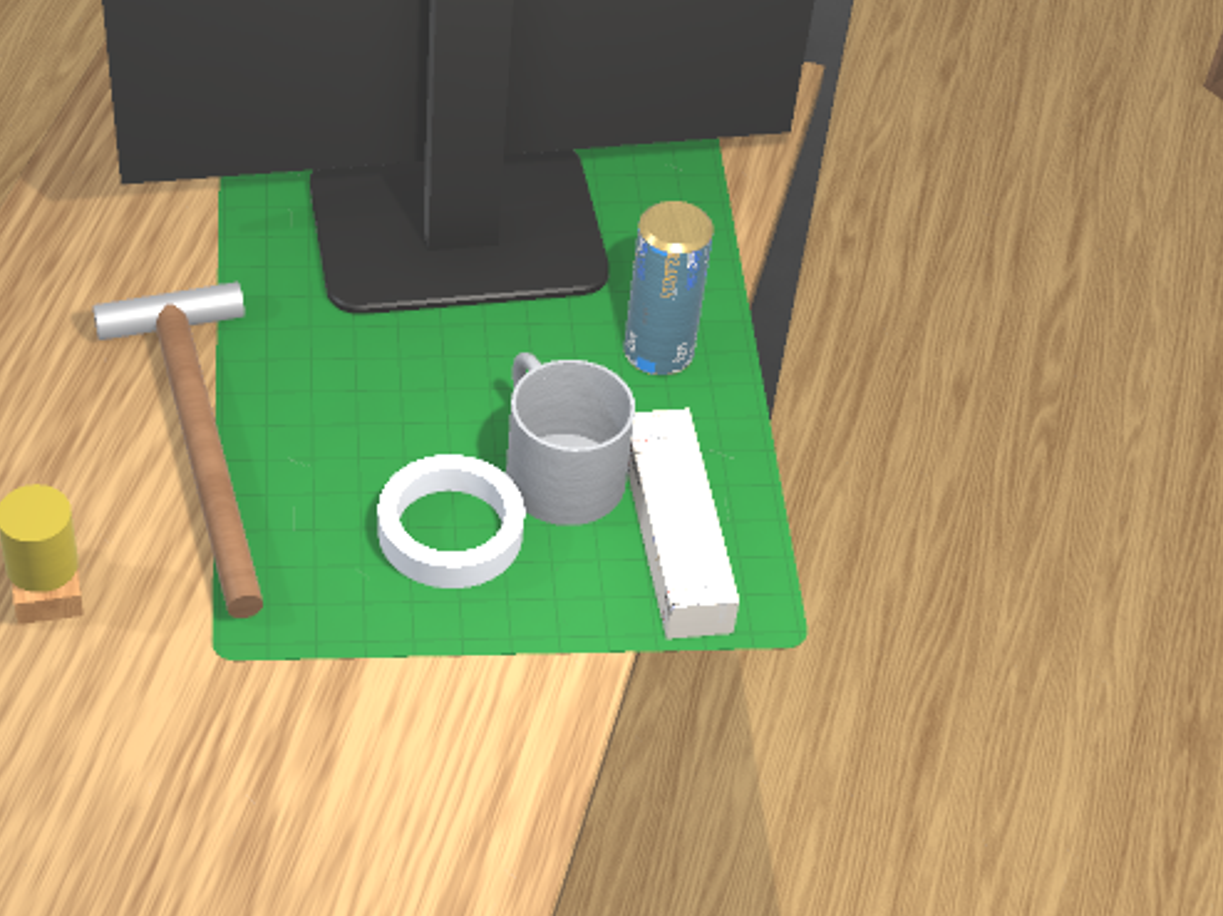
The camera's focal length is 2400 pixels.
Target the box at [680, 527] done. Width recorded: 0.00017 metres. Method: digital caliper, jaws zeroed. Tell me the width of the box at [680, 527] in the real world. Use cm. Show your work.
0.00017 metres can't be right, so I'll go by the picture.
Depth ≈ 165.3 cm
Opposite edges: (644, 532), (716, 515)
Size in pixels = √((716 - 644)² + (532 - 515)²) = 74 px
Physical size = depth · size in pixels / focal length = 165.3 · 74 / 2400 = 5.1 cm
